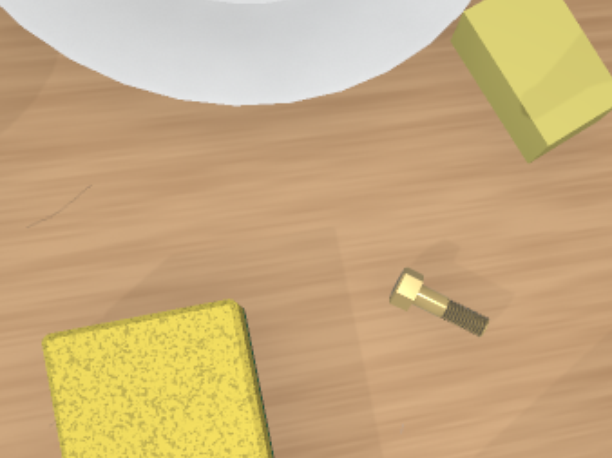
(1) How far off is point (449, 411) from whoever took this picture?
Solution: 20.7 cm
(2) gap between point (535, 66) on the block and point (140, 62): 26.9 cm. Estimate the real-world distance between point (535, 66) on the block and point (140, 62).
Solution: 26.9 cm
